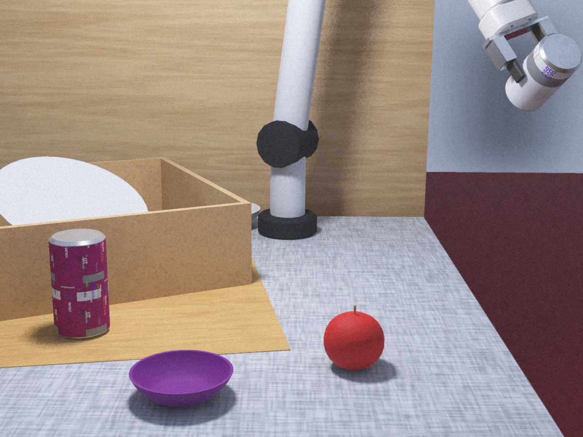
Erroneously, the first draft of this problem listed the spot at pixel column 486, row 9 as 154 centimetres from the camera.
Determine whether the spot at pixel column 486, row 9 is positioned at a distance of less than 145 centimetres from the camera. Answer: Yes
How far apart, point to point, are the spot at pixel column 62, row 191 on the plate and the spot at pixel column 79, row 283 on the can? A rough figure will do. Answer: 34 centimetres
